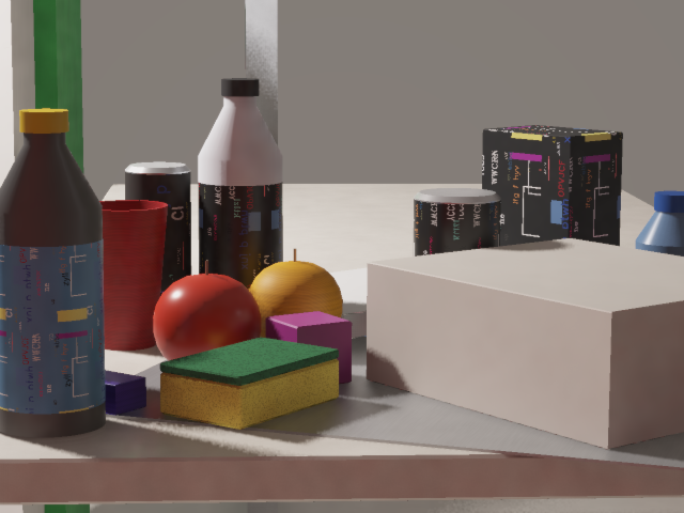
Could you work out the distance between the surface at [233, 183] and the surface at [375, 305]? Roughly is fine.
Roughly 20 centimeters
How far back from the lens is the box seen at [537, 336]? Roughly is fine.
Roughly 109 centimeters
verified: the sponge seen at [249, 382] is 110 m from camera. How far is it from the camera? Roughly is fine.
110 m can't be right. It looks like about 110 centimeters.
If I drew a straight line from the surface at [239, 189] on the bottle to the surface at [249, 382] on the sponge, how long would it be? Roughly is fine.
Roughly 30 centimeters
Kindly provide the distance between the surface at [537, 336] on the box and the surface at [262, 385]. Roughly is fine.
Roughly 18 centimeters
